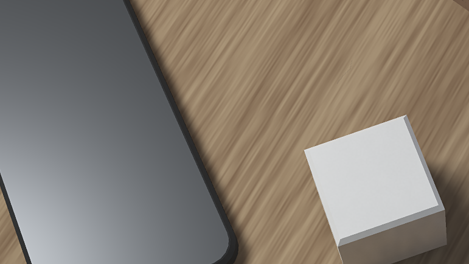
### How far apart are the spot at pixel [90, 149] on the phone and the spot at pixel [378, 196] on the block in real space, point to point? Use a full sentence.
Measured in 3D, the distance from the spot at pixel [90, 149] on the phone to the spot at pixel [378, 196] on the block is 11.1 centimeters.

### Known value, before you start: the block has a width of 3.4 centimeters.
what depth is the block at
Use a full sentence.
The block sits 32.9 centimeters from the camera.

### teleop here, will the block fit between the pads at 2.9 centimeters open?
No

